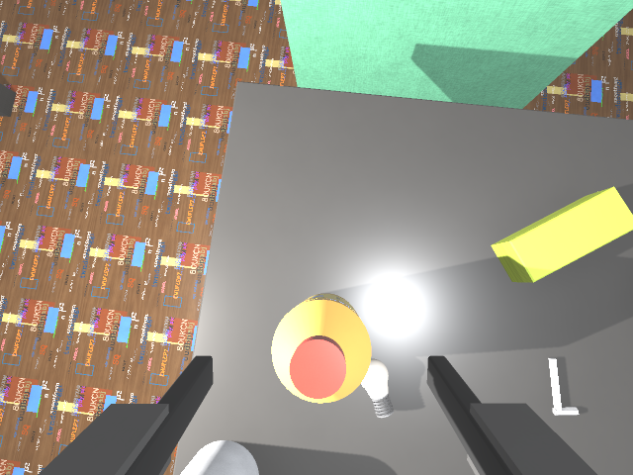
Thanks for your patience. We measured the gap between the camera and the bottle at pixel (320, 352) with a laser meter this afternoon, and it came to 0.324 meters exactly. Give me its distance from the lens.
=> 0.324 meters
